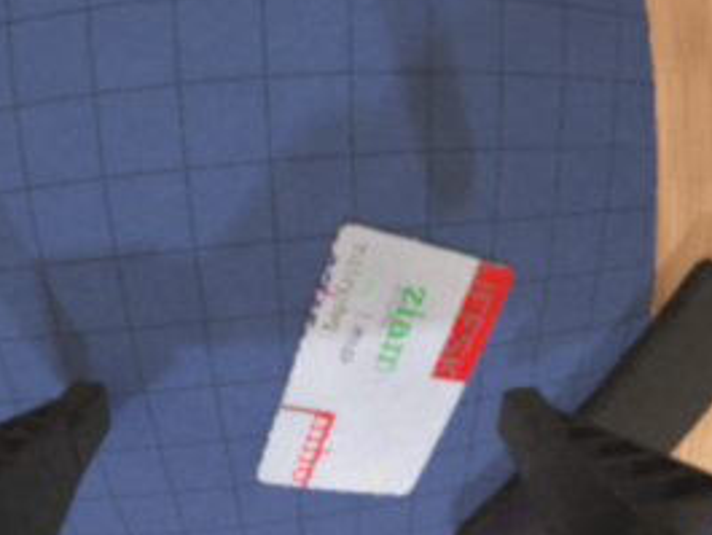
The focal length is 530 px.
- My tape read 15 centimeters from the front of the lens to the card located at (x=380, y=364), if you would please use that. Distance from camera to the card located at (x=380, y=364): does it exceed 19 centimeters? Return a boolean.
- false
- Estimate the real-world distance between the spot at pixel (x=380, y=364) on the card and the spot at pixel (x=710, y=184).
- roughly 13 centimeters
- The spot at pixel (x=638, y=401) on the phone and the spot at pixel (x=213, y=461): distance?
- roughly 15 centimeters
